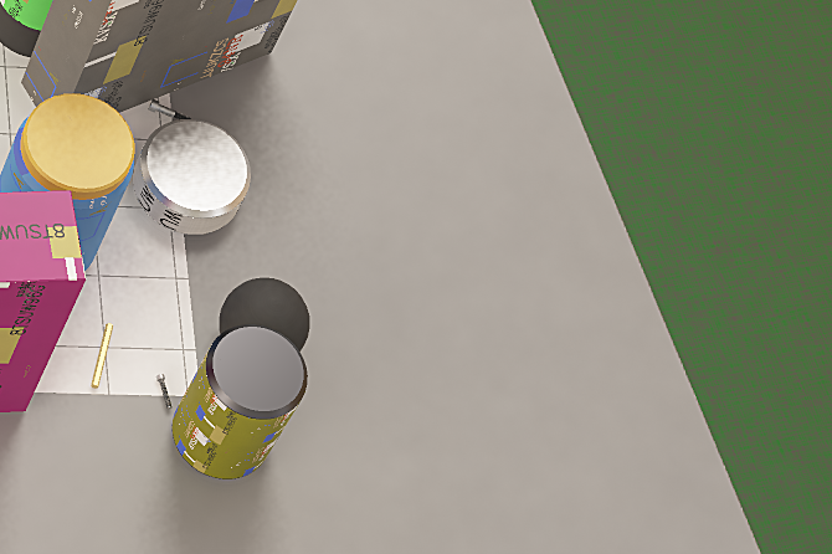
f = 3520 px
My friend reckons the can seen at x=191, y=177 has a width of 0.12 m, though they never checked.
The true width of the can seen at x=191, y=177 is 0.08 m.
